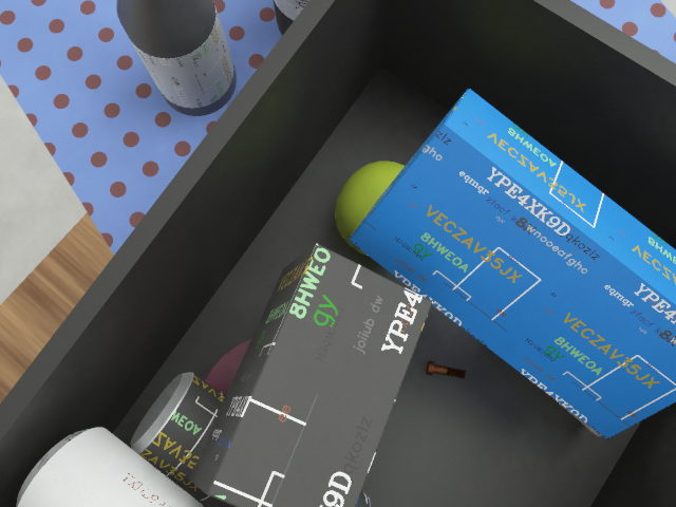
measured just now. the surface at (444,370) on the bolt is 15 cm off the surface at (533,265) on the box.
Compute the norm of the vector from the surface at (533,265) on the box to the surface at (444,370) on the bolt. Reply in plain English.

From the surface at (533,265) on the box to the surface at (444,370) on the bolt it is 15 cm.

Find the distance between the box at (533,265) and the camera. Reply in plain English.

The z-distance from the camera to the box at (533,265) is 34.9 cm.

